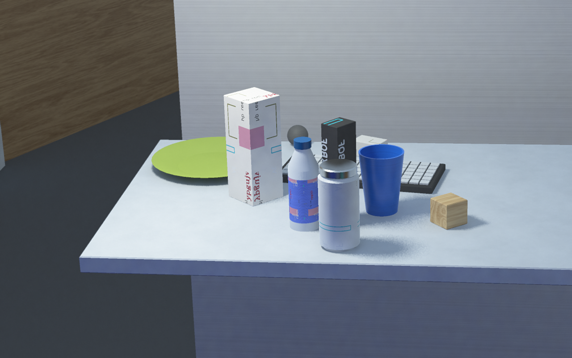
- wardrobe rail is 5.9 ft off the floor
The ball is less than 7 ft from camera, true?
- Nope.
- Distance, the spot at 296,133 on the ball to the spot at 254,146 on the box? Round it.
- 1 ft.
